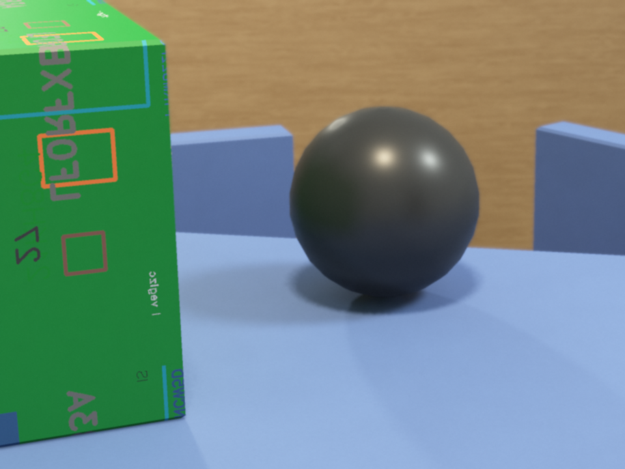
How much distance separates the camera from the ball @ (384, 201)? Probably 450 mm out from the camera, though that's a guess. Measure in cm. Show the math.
Real size: about 4.1 cm
Edges: (290, 201), (478, 201)
Size in pixels = 478 - 290 = 188 px
Focal length: about 1420 px
Distance from the camera = focal length * real size / size in pixels = 1420 * 4.1 / 188 = 31.0 cm
